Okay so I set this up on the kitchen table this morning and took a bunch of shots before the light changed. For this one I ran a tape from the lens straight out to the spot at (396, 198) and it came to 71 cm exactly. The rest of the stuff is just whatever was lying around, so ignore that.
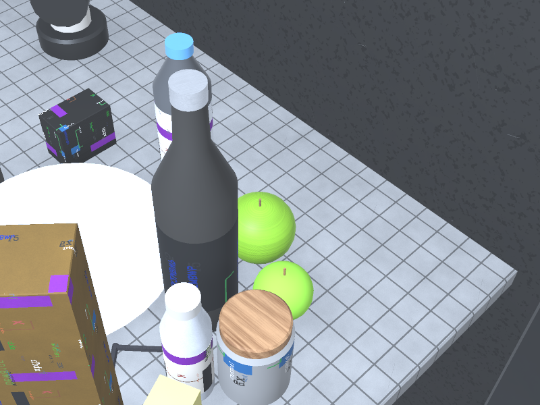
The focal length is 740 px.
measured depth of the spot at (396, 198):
71 cm.
